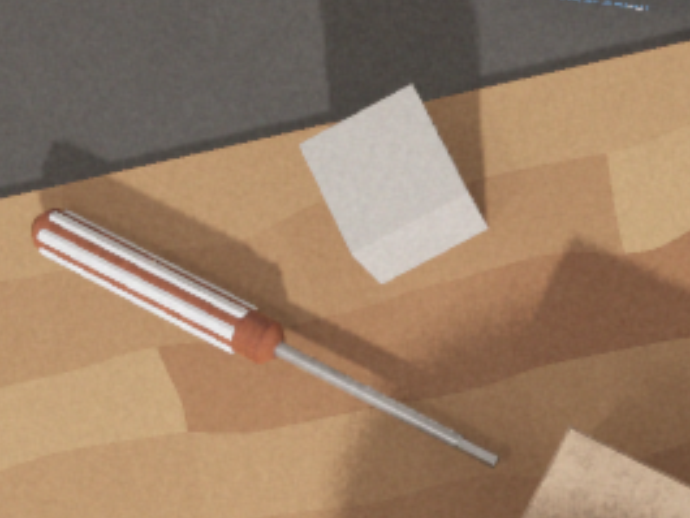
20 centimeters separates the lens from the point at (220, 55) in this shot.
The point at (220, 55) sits 20 centimeters from the camera.
